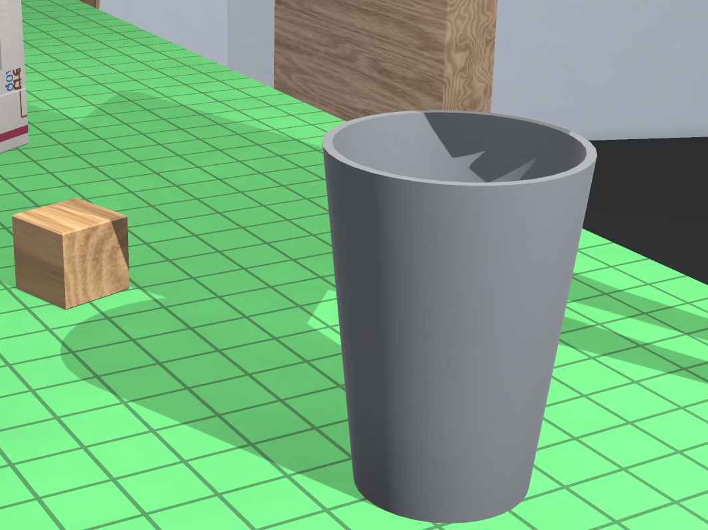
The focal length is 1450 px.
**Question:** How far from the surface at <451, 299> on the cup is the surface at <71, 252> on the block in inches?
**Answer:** 9.1 inches.

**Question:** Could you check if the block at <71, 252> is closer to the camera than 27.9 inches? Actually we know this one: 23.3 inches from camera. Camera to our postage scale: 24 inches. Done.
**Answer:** Yes.

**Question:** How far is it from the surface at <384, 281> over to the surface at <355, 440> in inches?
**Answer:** 2.6 inches.

